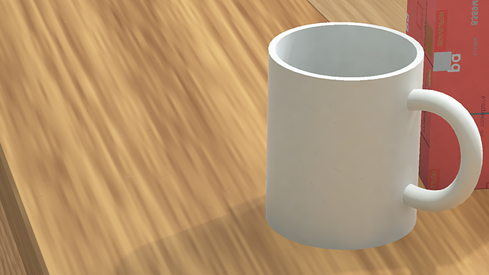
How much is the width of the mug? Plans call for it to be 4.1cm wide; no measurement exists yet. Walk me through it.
Distance from the camera ~ 108.5 cm
Edge pixels: (267, 134), (480, 138)
Apparent size = sqrt((480 - 267)**2 + (138 - 134)**2) = 213 px
Focal length ~ 2360 px
True size = distance from the camera * apparent size / focal length = 108.5 * 213 / 2360 = 9.8 cm
